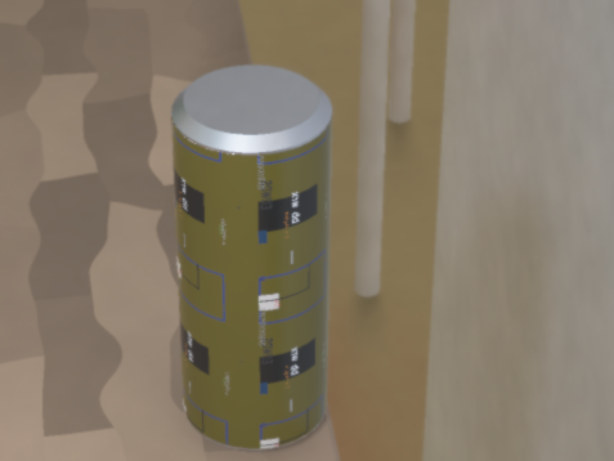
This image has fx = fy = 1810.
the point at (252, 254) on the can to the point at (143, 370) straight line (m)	0.112
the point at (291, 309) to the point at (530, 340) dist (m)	0.636
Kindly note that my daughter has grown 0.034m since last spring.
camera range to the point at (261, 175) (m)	0.579
